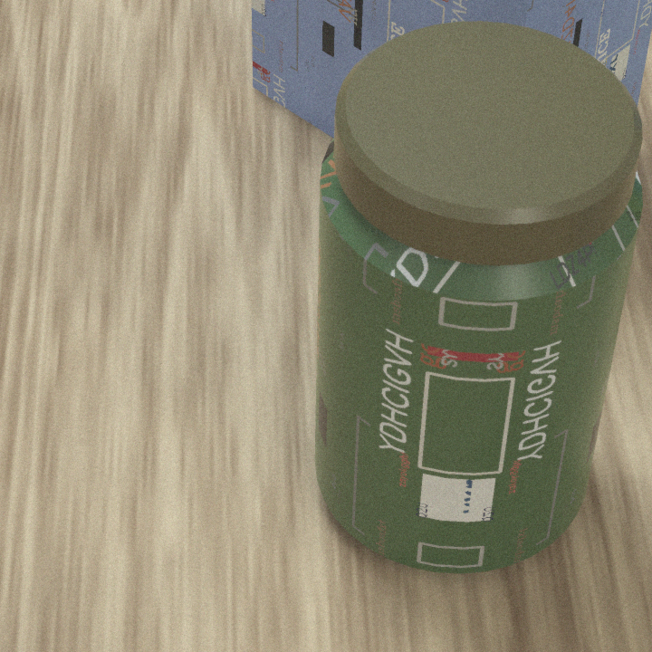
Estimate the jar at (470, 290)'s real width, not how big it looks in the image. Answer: 2.5 in
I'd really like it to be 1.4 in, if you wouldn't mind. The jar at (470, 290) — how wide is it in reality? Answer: 2.5 in
